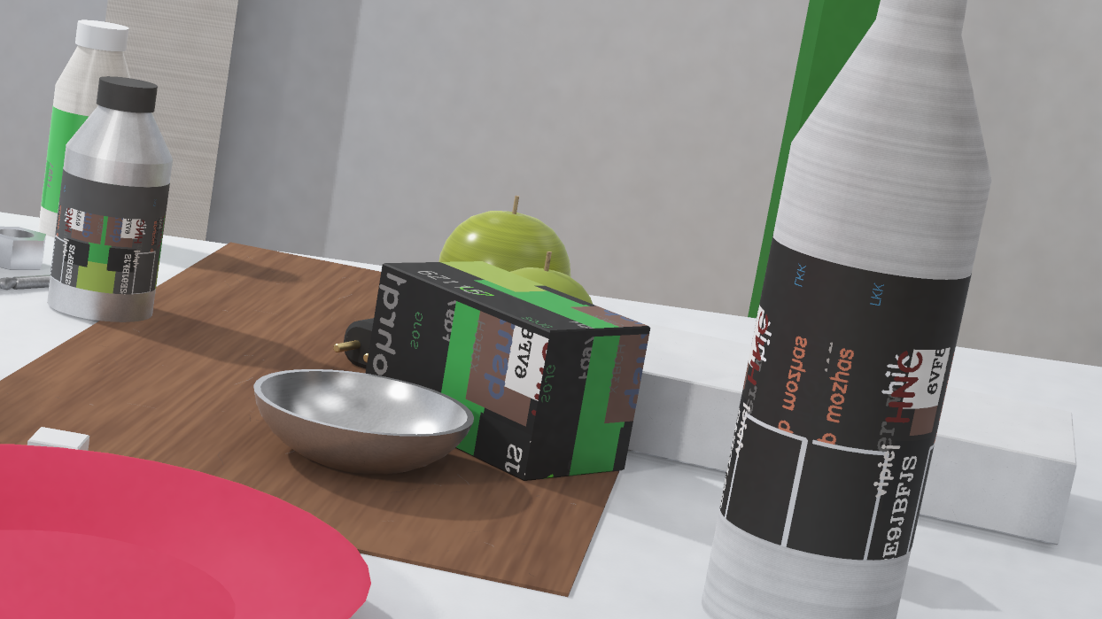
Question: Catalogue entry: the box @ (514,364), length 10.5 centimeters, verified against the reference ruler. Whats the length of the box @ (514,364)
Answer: 10.5 centimeters.

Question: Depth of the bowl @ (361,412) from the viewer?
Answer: 81.7 centimeters.

